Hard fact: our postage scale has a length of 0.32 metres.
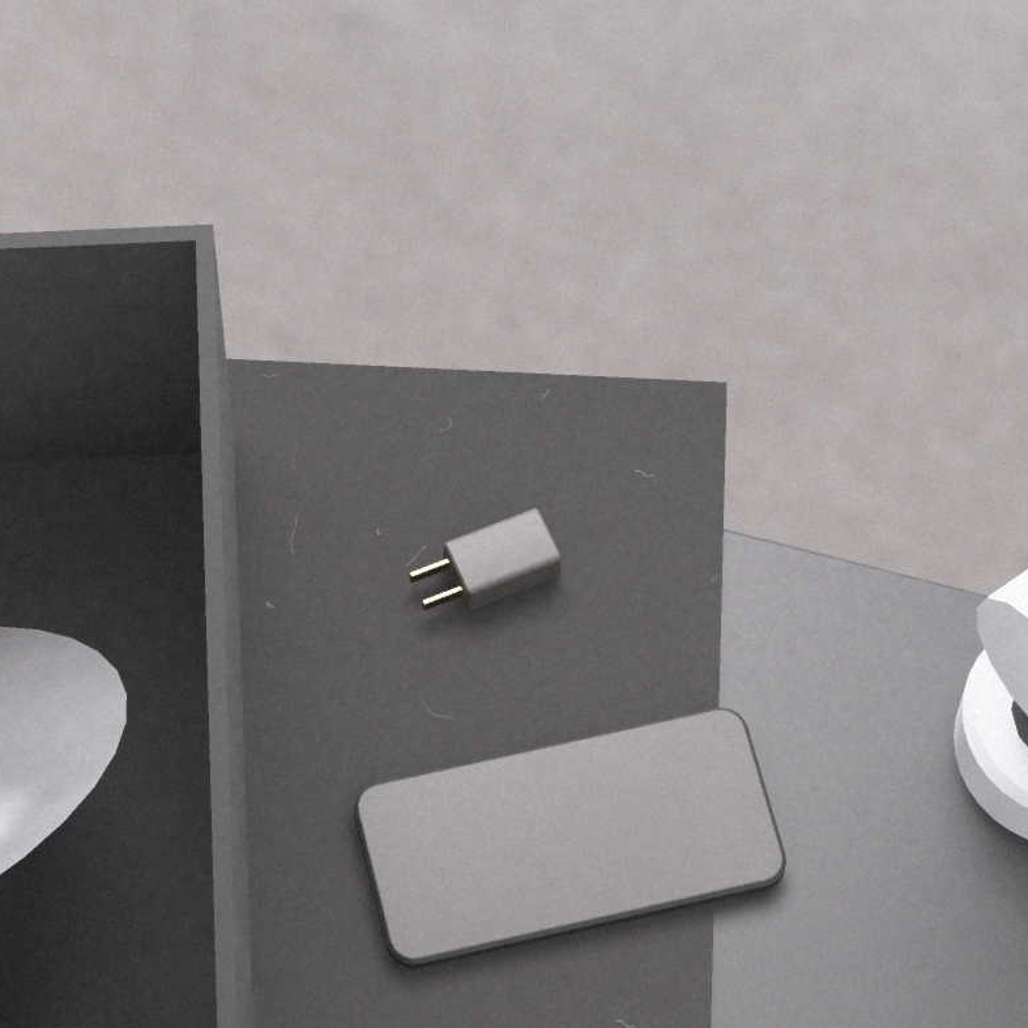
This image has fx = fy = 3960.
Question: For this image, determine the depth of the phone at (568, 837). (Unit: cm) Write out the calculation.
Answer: Actual size: about 15.3 cm
Edges: (370, 881), (765, 792)
Size in pixels = sqrt((765 - 370)^2 + (881 - 792)^2) = 405 px
Distance from the camera = focal length * actual size / size in pixels = 3960 * 15.3 / 405 = 149.6 cm
